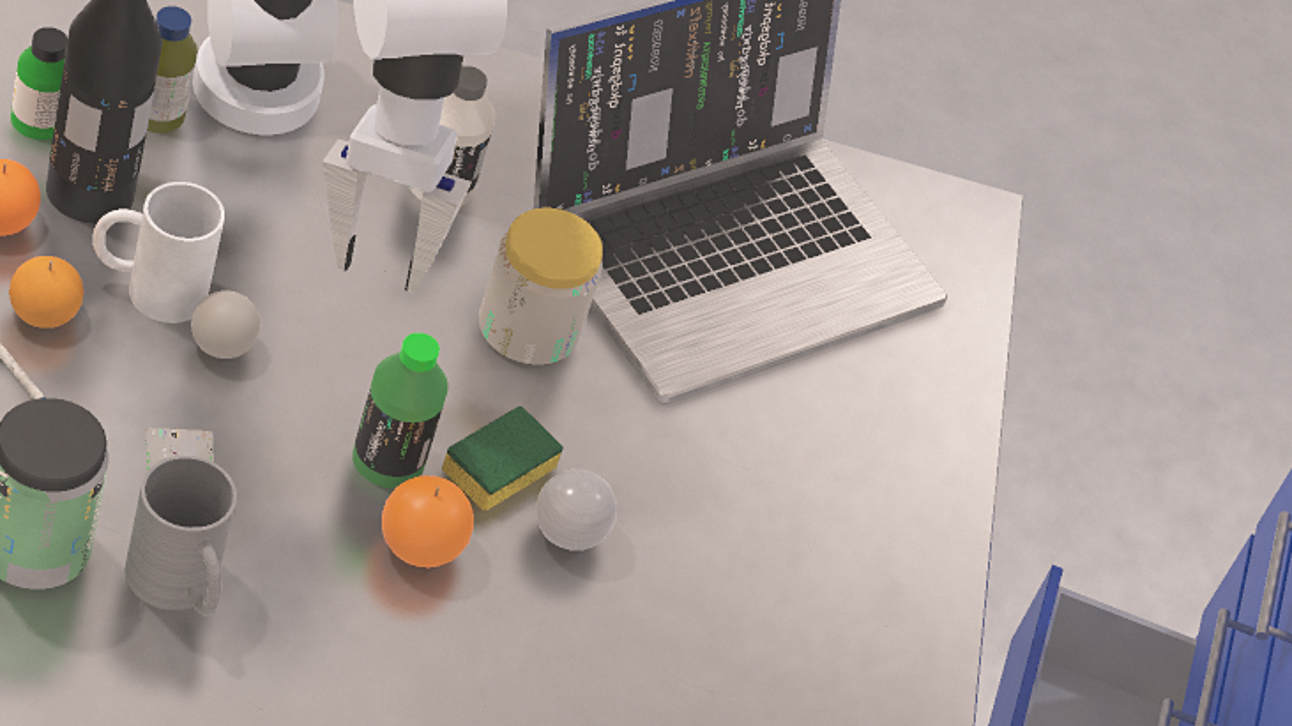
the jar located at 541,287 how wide 0.3 ft
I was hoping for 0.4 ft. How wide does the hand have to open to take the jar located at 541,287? 0.3 ft
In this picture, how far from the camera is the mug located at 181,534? 8 ft
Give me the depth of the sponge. 8.7 ft
